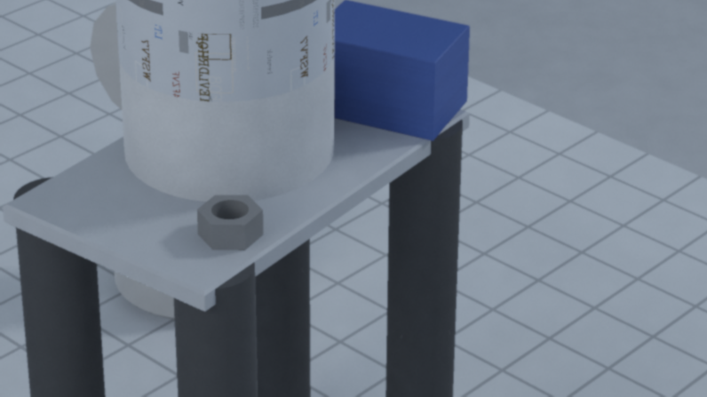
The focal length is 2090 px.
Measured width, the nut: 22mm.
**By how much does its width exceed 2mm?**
20mm.

